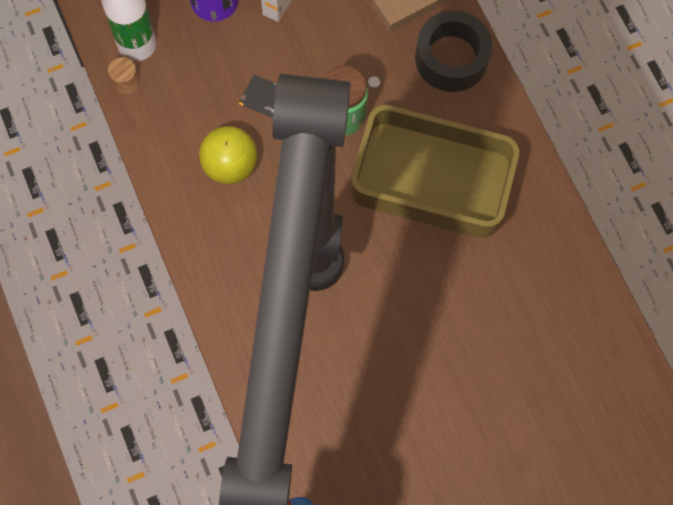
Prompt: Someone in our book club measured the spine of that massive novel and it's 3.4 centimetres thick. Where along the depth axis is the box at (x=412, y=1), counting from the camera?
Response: 177.7 centimetres

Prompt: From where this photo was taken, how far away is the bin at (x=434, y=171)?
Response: 171.8 centimetres

